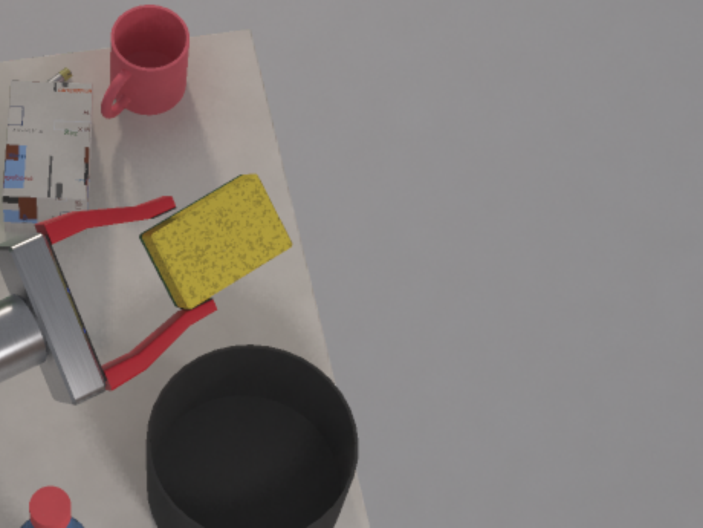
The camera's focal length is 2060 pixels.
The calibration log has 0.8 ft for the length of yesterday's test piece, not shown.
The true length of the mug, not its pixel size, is 0.3 ft.
